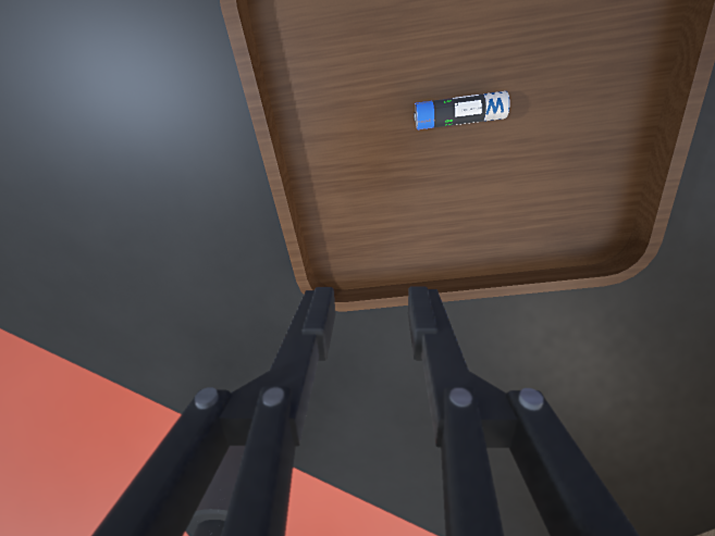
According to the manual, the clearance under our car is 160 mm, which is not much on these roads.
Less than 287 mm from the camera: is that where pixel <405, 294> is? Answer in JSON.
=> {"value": true}
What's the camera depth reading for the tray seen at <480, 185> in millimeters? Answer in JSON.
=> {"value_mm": 212}
